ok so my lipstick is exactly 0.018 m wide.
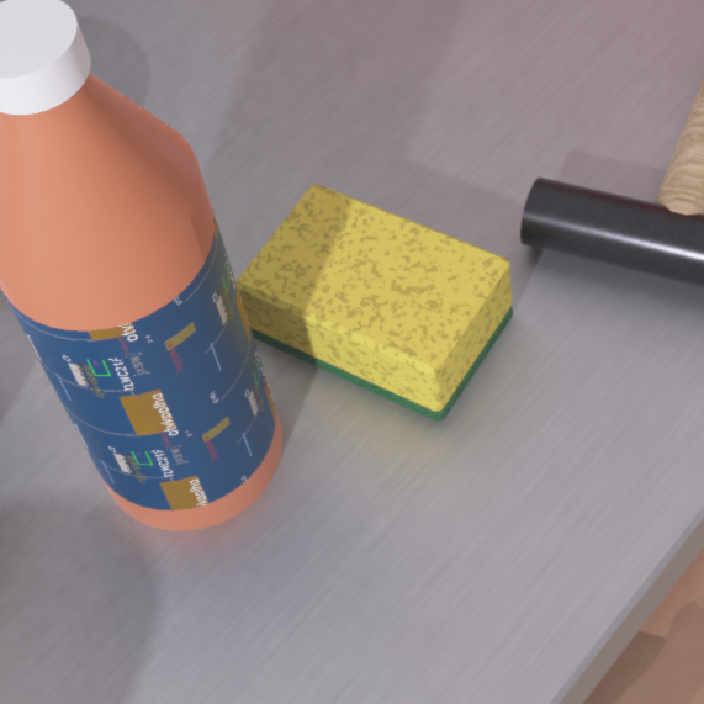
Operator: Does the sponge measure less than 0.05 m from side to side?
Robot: no
